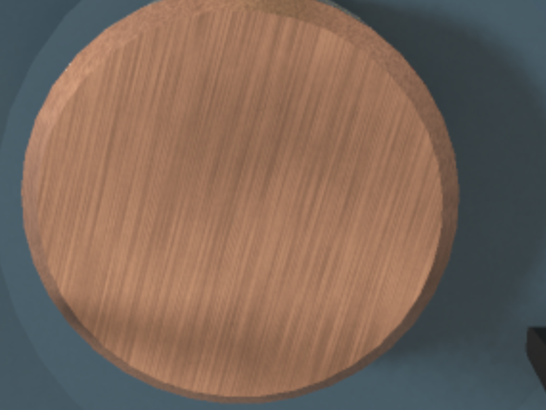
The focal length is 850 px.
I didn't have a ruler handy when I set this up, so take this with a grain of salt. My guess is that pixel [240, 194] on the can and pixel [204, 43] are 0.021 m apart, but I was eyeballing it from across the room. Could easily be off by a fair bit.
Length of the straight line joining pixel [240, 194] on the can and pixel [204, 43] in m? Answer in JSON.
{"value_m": 0.029}
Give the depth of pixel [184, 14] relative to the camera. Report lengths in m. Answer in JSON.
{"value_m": 0.151}
